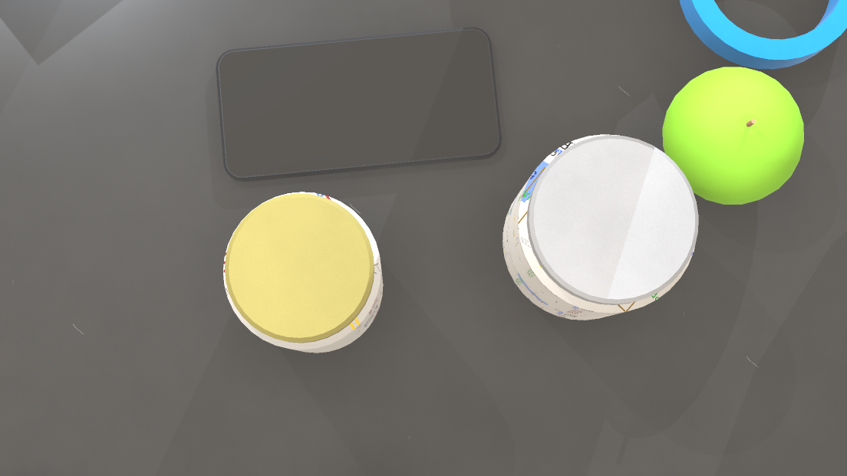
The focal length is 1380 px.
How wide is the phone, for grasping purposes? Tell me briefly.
The true width of the phone is 7.5 centimetres.
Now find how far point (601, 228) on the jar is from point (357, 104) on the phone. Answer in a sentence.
The direct distance between point (357, 104) on the phone and point (601, 228) on the jar works out to 18.2 centimetres.
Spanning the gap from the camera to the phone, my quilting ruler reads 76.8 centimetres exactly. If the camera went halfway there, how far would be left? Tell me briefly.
That would be 38.4 centimetres.
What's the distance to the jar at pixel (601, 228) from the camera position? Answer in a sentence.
In camera coordinates, the jar at pixel (601, 228) has a depth of 64.4 centimetres.
